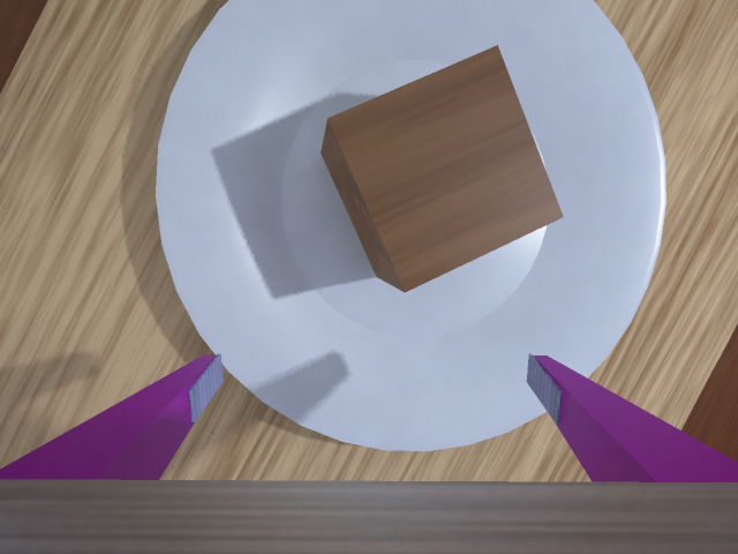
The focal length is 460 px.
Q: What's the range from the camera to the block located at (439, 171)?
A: 145 millimetres.
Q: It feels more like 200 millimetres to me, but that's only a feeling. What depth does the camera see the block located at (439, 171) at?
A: 145 millimetres.
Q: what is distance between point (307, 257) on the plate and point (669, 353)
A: 186 millimetres.
